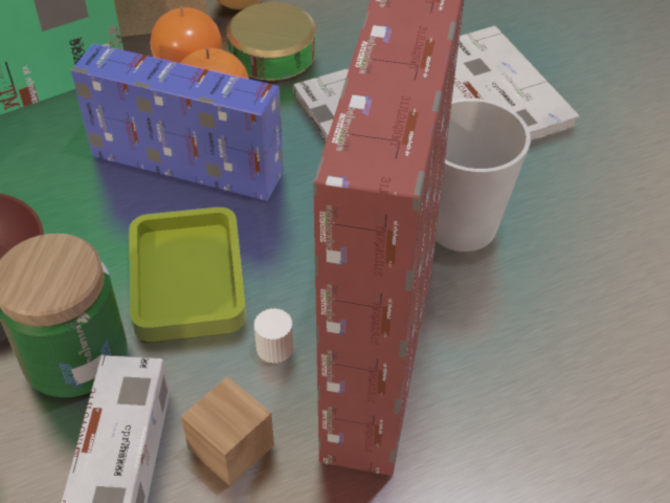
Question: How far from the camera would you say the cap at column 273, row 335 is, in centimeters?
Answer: about 70 cm

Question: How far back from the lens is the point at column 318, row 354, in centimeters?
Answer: about 57 cm

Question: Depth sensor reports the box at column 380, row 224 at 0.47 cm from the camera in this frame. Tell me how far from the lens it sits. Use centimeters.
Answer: 0.47 cm can't be right. It looks like about 47.6 cm.

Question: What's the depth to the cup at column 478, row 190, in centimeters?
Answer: about 72.6 cm

